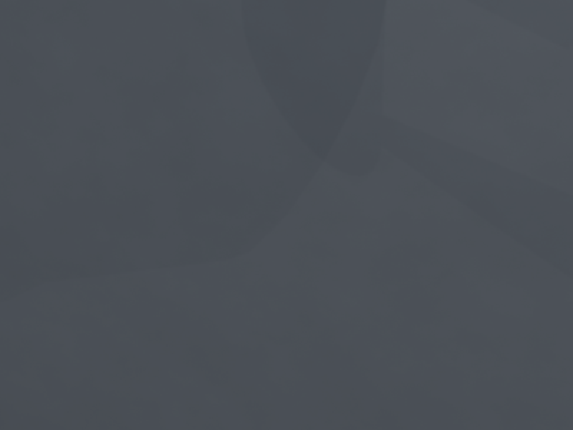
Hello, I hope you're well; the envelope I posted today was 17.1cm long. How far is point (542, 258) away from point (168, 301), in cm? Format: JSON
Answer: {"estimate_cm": 24.6}
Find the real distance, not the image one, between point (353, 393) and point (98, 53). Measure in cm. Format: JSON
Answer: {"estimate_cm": 27.7}
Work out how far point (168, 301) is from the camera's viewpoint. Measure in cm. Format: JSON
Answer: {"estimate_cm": 116.6}
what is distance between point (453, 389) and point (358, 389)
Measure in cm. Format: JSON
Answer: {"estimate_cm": 6.2}
